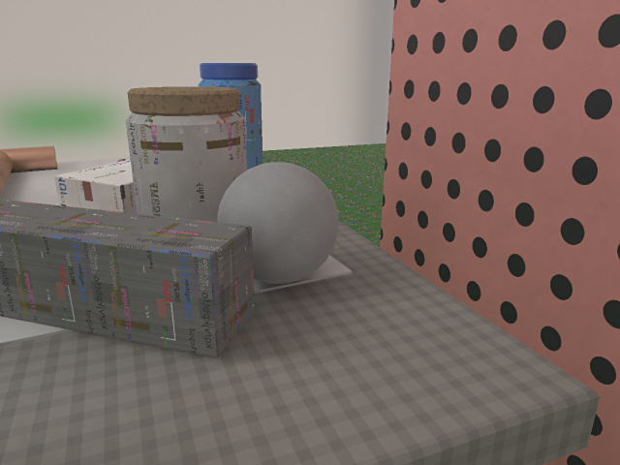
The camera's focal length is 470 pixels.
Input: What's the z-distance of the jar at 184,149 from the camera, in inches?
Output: 11.7
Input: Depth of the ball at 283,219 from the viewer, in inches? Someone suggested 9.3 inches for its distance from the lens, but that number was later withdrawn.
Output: 9
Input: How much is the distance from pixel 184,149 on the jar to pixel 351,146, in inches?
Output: 202.8
